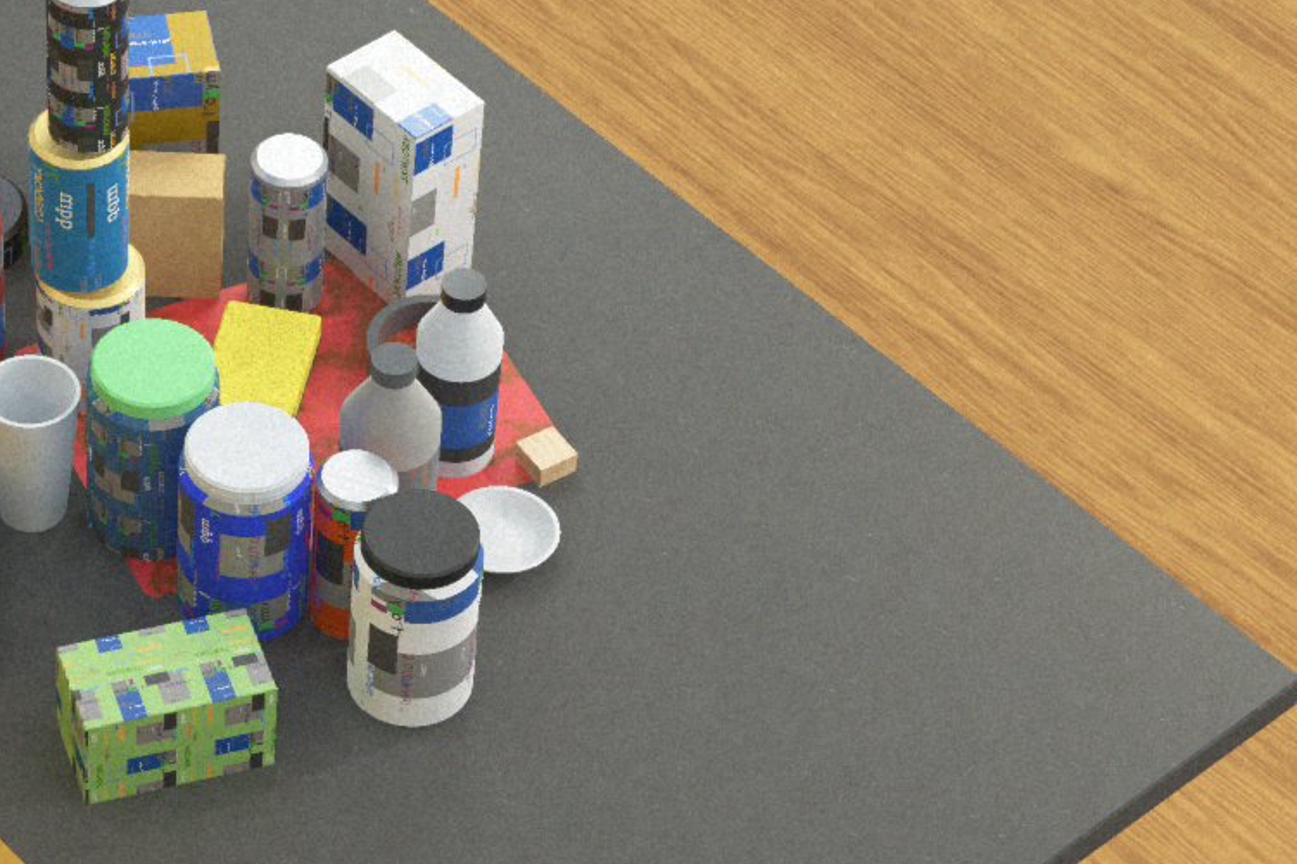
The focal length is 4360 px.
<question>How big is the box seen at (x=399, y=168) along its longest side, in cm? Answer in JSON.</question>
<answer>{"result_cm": 19}</answer>
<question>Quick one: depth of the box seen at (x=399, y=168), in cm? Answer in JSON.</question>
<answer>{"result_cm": 299}</answer>
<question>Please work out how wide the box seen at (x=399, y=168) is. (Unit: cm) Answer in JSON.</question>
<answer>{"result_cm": 11}</answer>
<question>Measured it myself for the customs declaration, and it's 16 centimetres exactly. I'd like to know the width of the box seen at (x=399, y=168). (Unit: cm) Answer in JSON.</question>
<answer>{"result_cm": 16}</answer>
